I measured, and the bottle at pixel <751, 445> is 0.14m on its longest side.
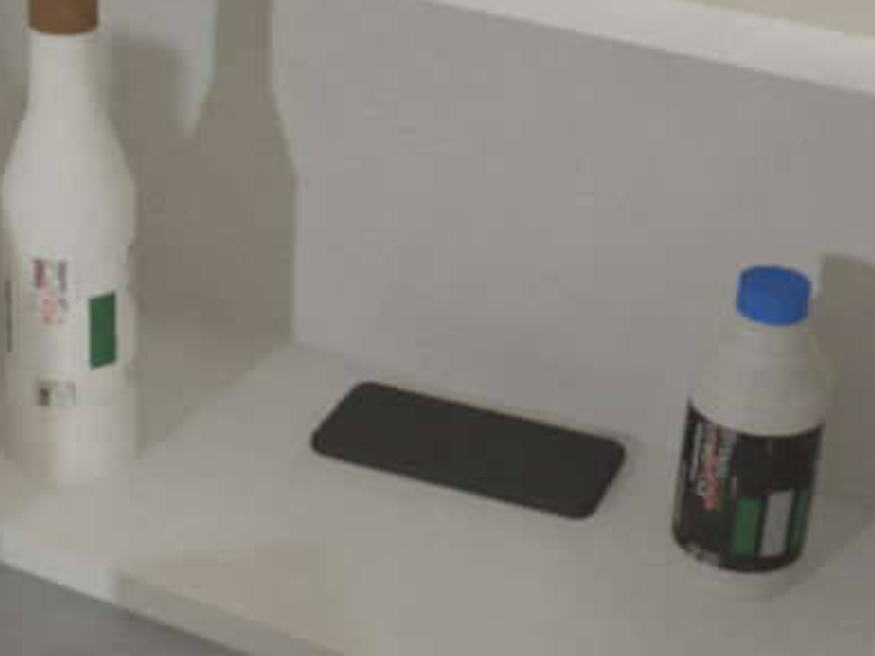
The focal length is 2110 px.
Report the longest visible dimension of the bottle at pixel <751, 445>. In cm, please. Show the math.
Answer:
True span ≈ 14.0 cm (your figure)
Answer: 14.0 cm
